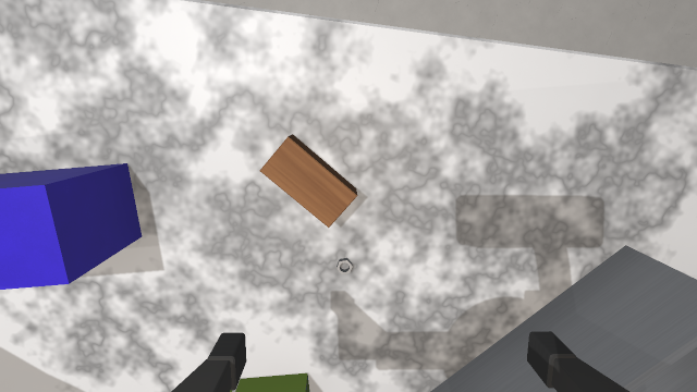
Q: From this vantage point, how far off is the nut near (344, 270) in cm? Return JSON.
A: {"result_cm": 28.1}
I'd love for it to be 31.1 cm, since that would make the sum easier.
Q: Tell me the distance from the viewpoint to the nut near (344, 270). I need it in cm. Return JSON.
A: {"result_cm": 28.1}
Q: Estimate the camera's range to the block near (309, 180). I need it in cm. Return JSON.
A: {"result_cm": 24.5}
